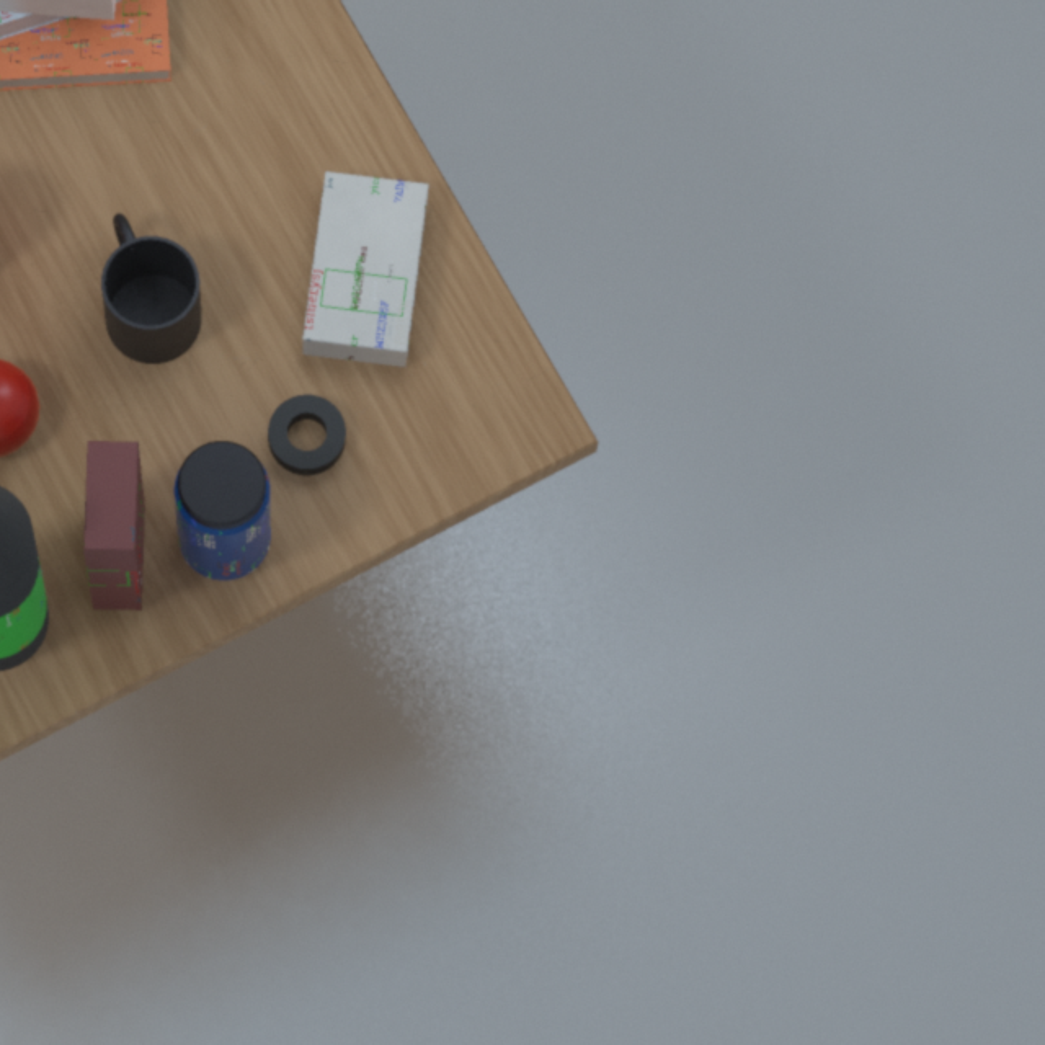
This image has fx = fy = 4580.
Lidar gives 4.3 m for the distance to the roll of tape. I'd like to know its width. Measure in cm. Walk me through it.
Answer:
Depth = 430.0 cm (from the question)
Opposite edges: (268, 435), (345, 435)
Apparent size = 345 − 268 = 77 px
Physical size = depth × apparent size ÷ focal length = 430.0 × 77 ÷ 4580 = 7.2 cm
